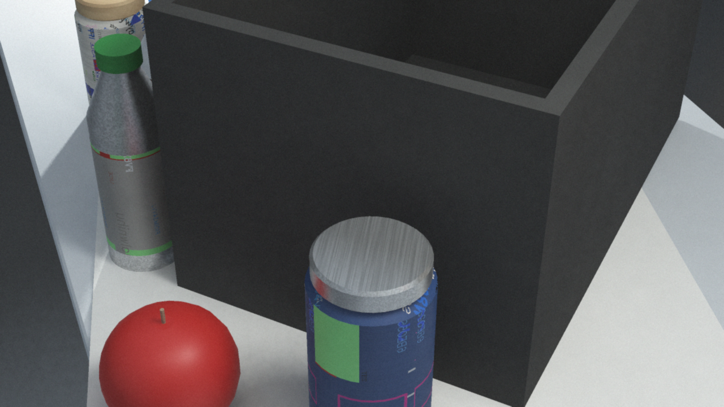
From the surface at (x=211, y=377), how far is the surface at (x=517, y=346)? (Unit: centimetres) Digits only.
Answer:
18.3
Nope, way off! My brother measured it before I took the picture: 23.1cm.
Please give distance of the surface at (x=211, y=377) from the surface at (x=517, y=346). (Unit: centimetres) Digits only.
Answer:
23.1
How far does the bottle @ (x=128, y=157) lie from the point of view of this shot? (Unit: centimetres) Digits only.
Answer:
97
